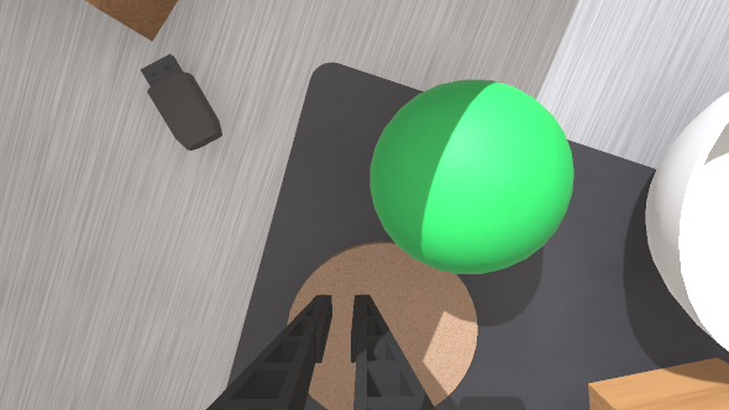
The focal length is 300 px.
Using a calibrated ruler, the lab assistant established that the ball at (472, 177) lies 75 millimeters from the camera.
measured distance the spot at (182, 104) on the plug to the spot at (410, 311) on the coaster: 137 millimeters
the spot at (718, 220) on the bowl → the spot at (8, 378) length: 354 millimeters
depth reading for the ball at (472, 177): 75 millimeters
